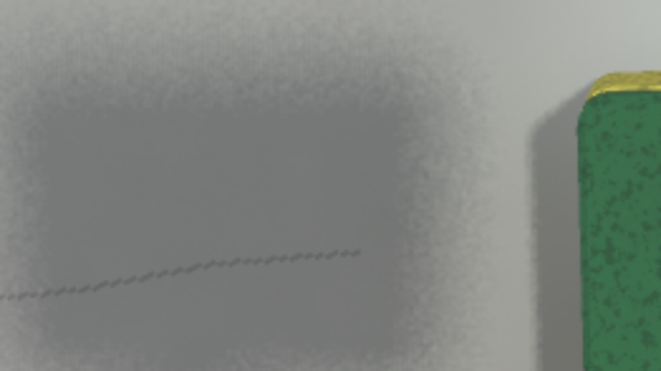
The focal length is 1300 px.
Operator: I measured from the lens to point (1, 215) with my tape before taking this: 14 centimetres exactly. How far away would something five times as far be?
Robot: That comes to 70 centimetres.
